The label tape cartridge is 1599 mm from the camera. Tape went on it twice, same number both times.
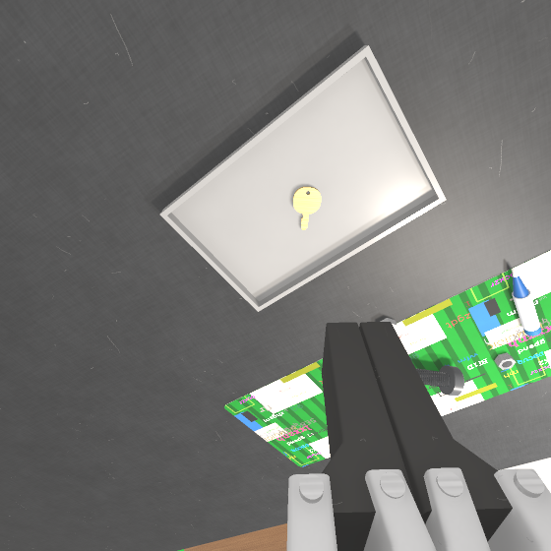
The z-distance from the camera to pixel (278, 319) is 430 mm.
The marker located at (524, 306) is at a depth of 398 mm.
